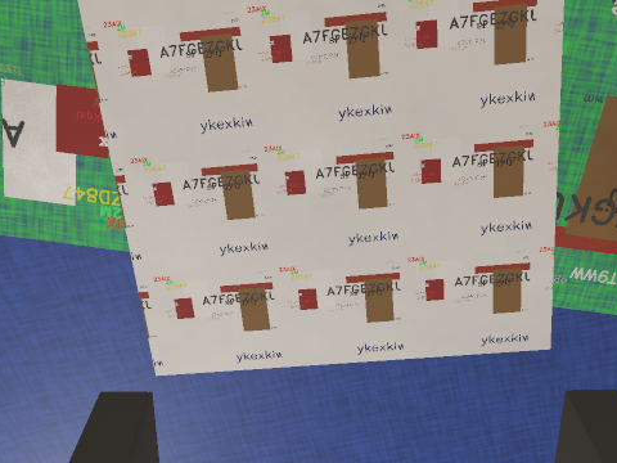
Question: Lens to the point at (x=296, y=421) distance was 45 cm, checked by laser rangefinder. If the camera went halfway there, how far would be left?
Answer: 22.5 cm

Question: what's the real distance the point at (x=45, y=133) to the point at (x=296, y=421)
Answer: 20.5 cm

